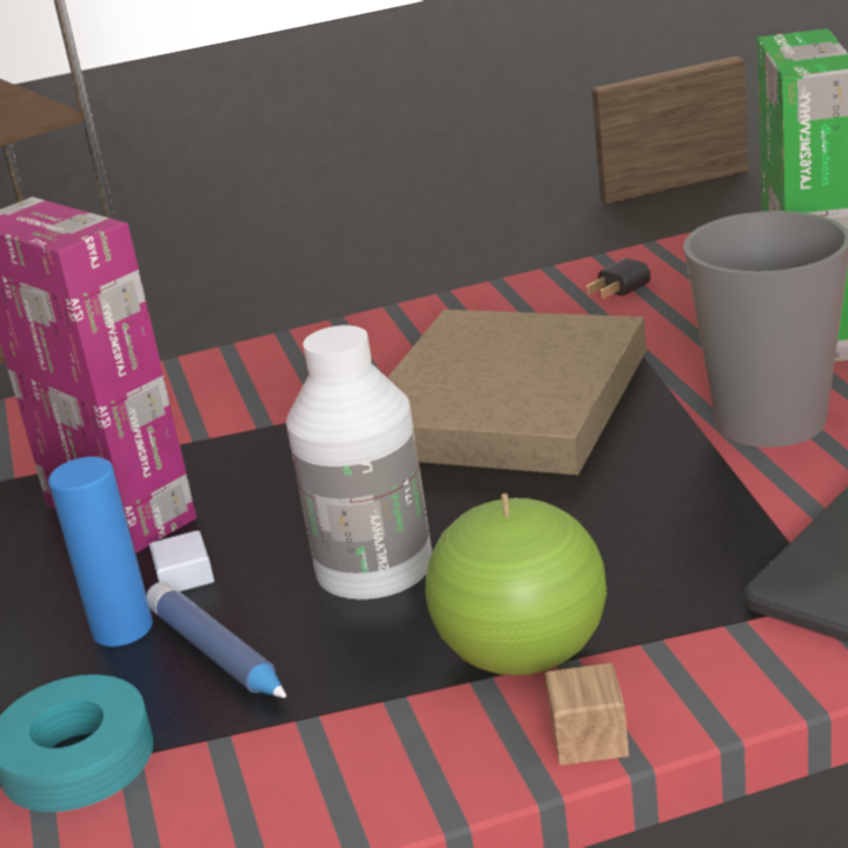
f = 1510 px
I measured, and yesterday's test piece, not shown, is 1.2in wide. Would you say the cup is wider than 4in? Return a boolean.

false

